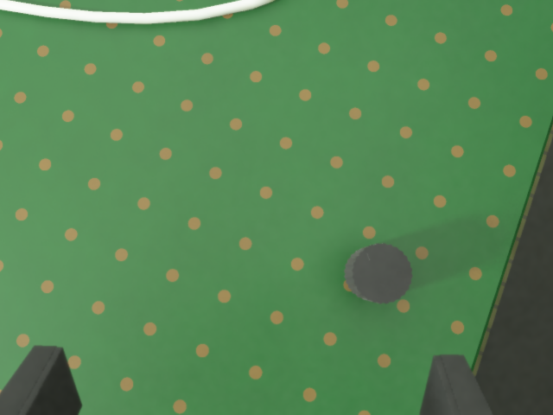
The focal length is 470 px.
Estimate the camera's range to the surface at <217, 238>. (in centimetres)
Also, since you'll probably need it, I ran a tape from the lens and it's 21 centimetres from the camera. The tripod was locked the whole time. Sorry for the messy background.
21 centimetres.
